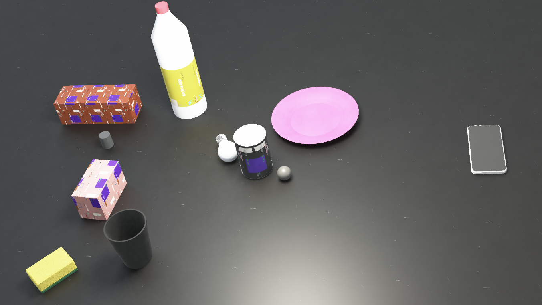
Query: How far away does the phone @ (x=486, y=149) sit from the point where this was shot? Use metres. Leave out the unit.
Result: 1.76
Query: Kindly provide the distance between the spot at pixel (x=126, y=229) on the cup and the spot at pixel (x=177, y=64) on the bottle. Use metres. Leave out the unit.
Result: 0.44
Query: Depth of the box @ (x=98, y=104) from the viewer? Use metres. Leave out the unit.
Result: 2.01
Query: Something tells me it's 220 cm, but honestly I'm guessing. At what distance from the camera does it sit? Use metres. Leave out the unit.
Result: 2.01
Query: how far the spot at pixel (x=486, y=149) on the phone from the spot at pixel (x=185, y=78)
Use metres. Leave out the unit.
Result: 0.73
